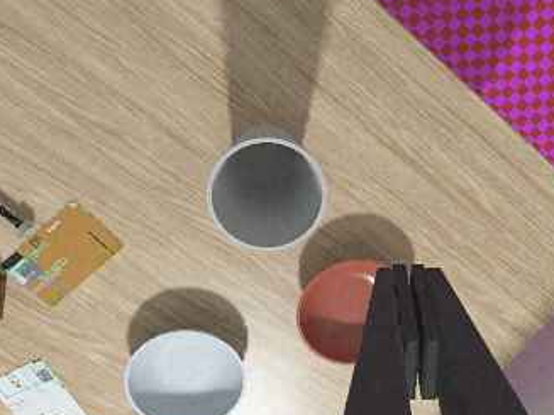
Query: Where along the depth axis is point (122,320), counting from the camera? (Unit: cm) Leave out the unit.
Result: 50.1
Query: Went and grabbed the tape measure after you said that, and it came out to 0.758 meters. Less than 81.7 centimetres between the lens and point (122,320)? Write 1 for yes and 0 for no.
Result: 1
